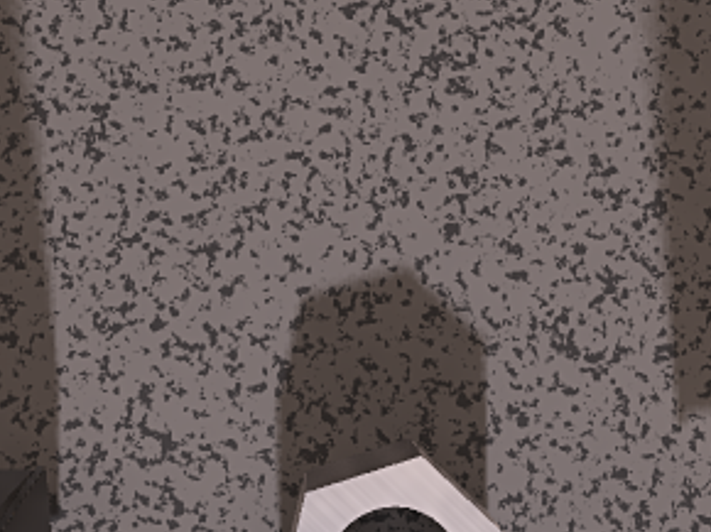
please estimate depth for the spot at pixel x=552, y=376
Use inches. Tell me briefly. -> Looks like 5.2 inches.
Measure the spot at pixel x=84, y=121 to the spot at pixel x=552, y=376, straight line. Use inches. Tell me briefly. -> It comes to 2.9 inches.
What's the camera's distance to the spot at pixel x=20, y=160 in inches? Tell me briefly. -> 5 inches.
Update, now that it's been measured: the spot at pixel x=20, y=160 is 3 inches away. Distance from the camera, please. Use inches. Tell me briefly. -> Using the given value, 3 inches.
